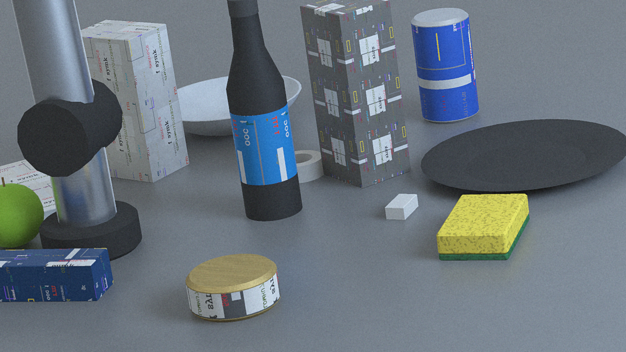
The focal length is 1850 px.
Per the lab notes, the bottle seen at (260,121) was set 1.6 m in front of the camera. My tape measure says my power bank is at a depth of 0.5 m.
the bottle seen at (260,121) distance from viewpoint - 1.6 m
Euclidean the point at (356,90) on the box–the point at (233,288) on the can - 0.3 m
